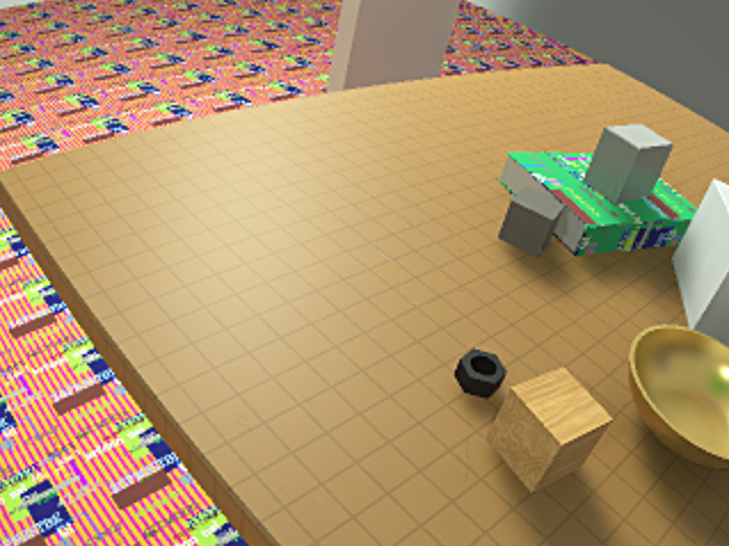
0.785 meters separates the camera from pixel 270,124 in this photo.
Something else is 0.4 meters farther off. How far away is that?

1.185 meters

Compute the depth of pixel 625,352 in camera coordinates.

approximately 0.558 meters

